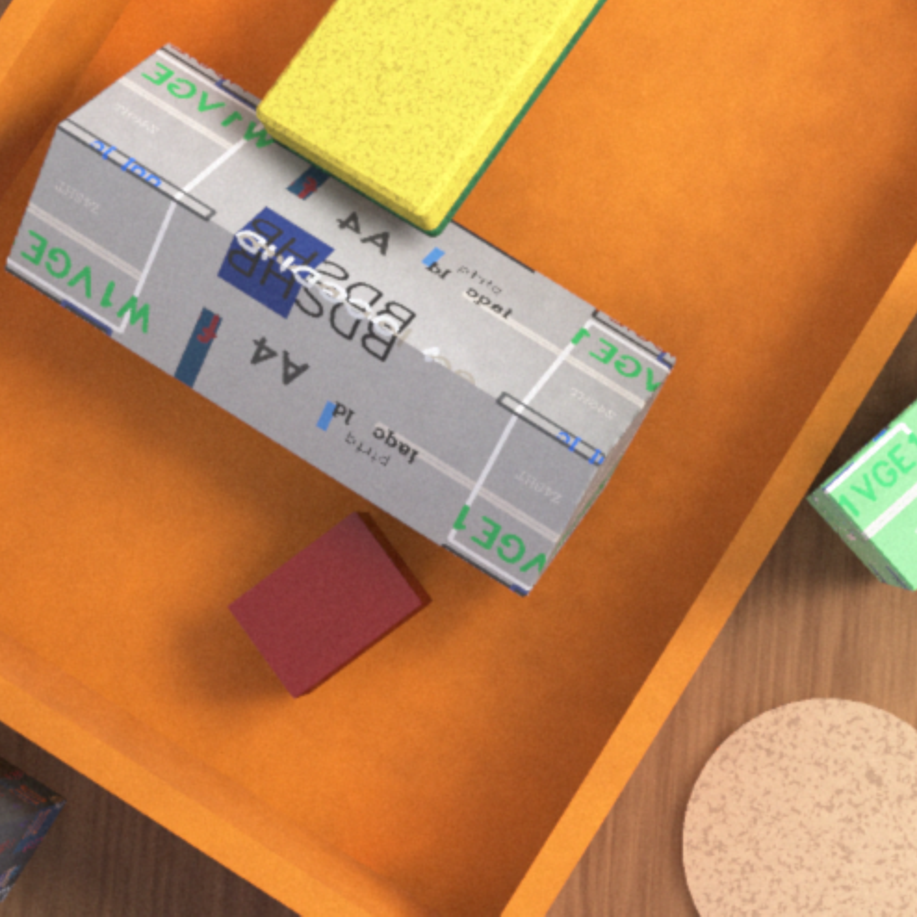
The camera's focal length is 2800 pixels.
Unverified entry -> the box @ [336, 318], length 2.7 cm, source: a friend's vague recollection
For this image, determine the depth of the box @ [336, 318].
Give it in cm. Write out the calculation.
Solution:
Physical span ≈ 20.4 cm
Endpoints: (55, 137), (606, 481)
Span in the image = √((606 - 55)² + (481 - 137)²) = 650 px
Depth = focal length · physical span / span in the image = 2800 · 20.4 / 650 = 87.9 cm
